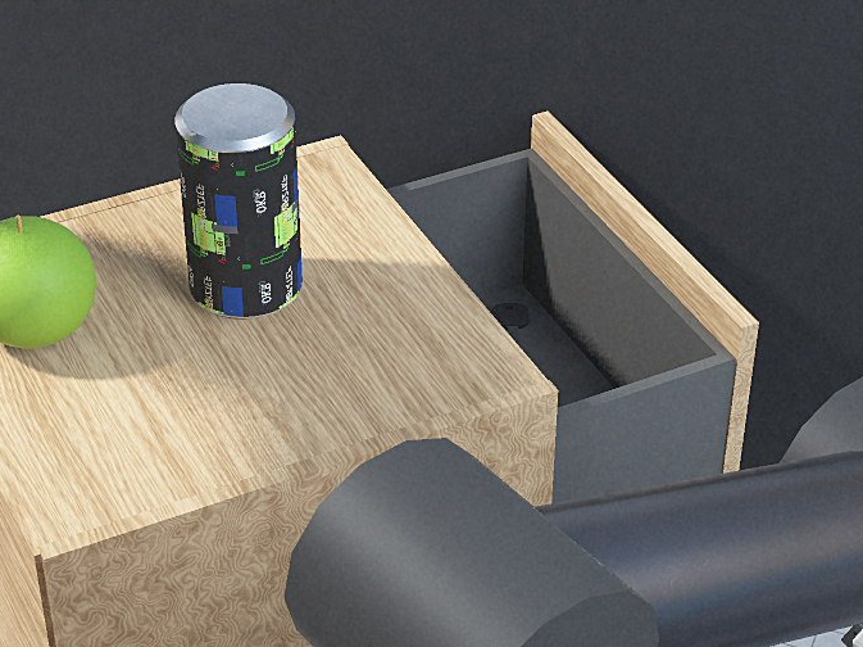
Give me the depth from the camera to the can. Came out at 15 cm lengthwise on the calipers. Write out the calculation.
True size ≈ 15.0 cm (your figure)
Opposite edges: (232, 83), (250, 319)
Apparent size = √((250 − 232)² + (319 − 83)²) = 237 px
Focal length ≈ 2110 px
Depth = focal length × true size ÷ apparent size = 2110 × 15.0 ÷ 237 = 133.5 cm
